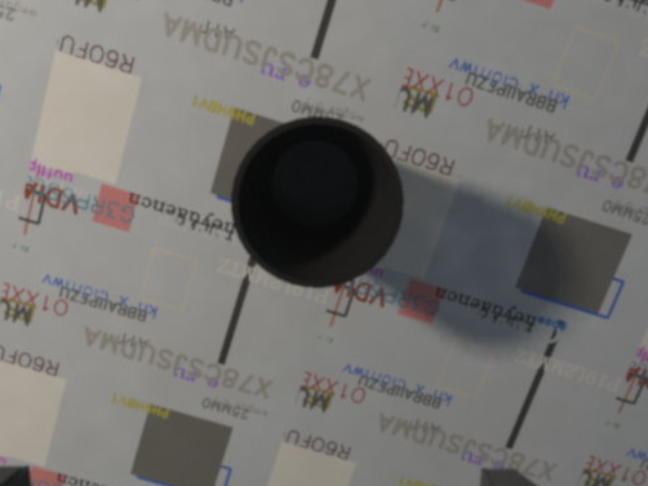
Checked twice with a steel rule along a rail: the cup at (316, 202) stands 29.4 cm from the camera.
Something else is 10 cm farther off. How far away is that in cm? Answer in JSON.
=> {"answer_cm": 39.4}
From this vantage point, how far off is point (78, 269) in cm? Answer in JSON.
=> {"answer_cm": 30.1}
